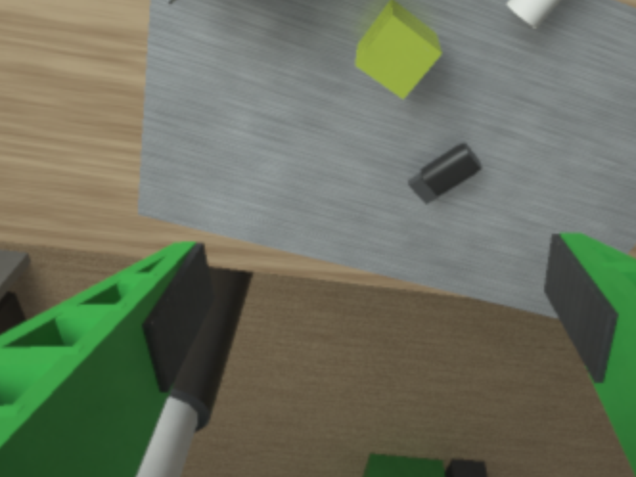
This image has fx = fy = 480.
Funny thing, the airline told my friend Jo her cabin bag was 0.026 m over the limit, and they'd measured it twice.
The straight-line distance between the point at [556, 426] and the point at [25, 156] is 2.465 m.
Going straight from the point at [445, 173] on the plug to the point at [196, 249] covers 0.232 m.
